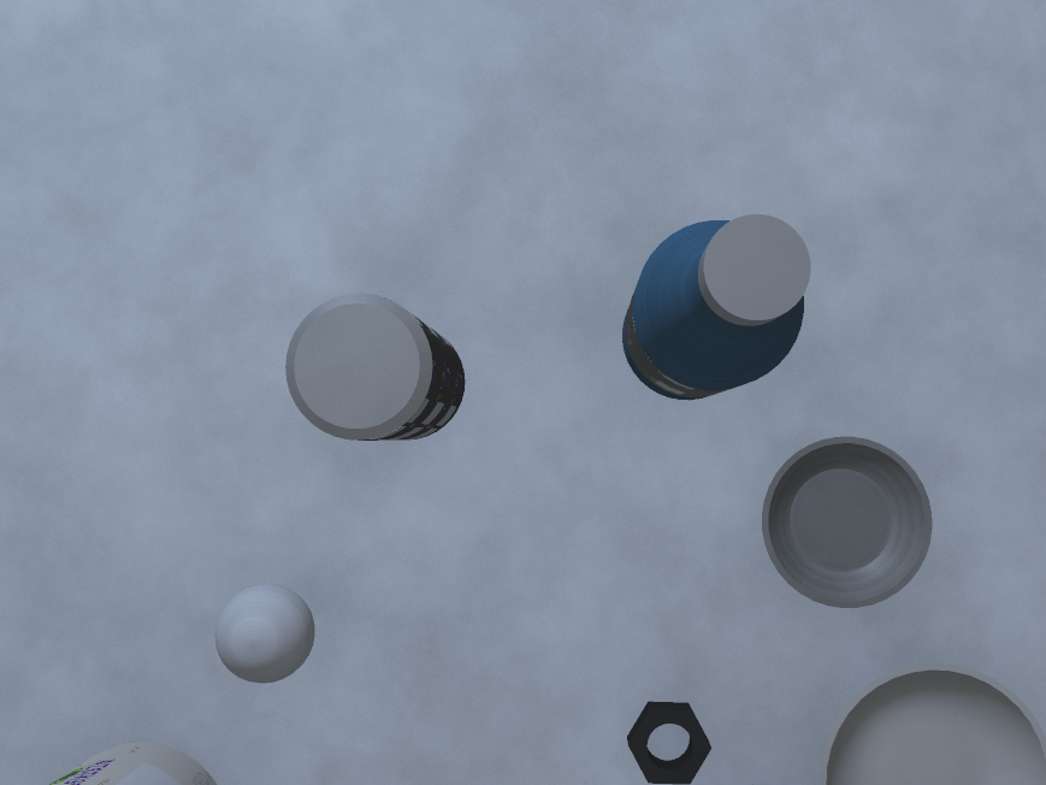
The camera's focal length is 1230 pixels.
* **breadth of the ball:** 0.042 meters
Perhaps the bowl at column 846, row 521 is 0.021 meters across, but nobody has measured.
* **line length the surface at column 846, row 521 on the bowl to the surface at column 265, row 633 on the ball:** 0.263 meters
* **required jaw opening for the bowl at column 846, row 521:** 0.076 meters
